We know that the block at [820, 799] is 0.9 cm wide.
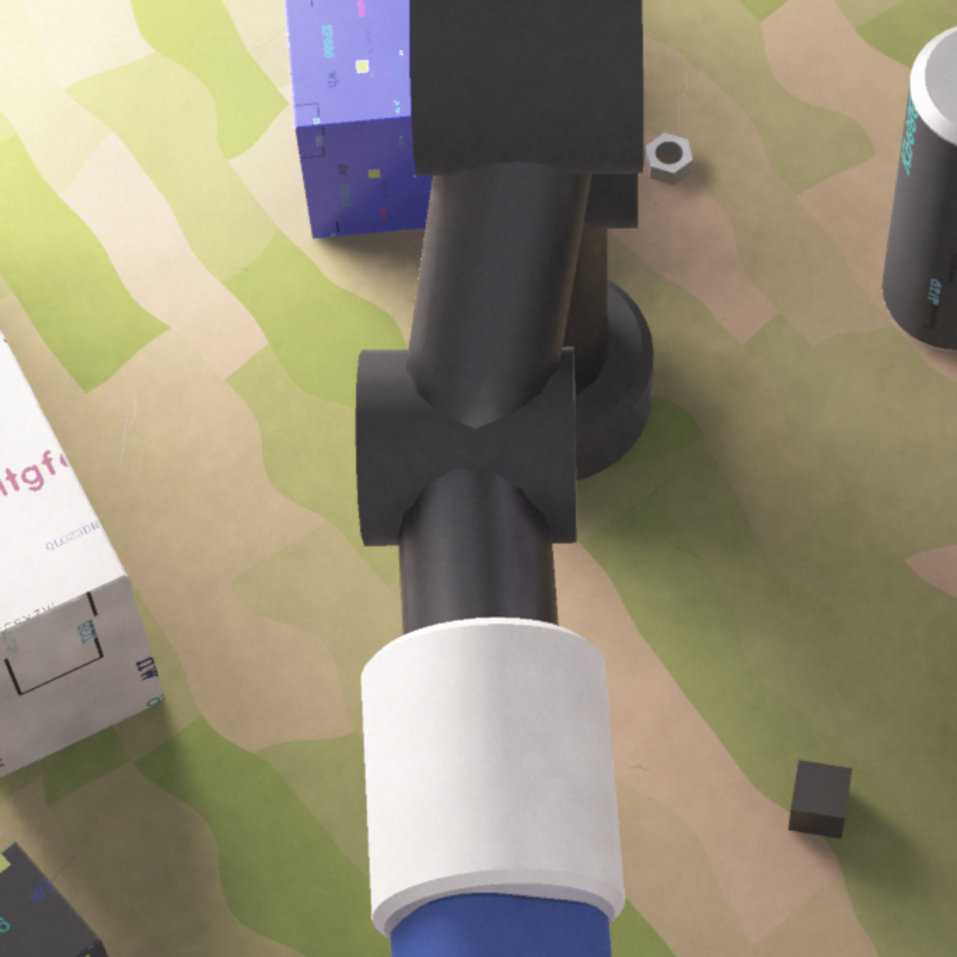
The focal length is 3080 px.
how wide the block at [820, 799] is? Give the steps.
Real size ≈ 0.9 cm (as stated)
Answer: 0.9 cm
